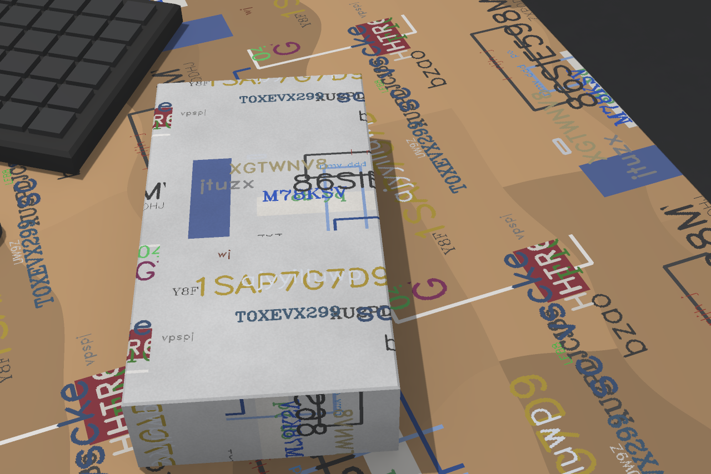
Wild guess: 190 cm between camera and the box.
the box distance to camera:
37.9 cm.
